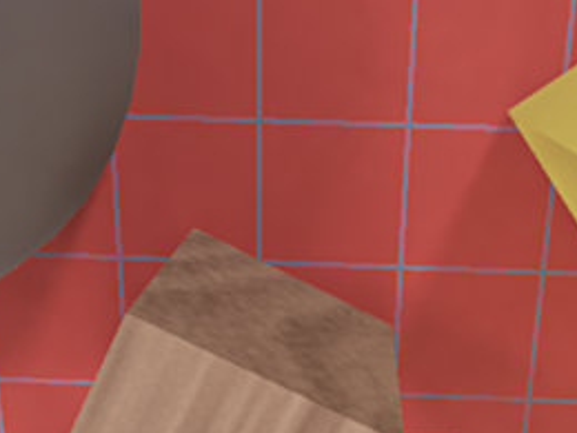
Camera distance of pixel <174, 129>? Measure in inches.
About 4.6 inches.
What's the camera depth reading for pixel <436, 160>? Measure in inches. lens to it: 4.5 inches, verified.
4.5 inches.
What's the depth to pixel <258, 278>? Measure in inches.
About 4.5 inches.
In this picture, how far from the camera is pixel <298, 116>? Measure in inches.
About 4.5 inches.
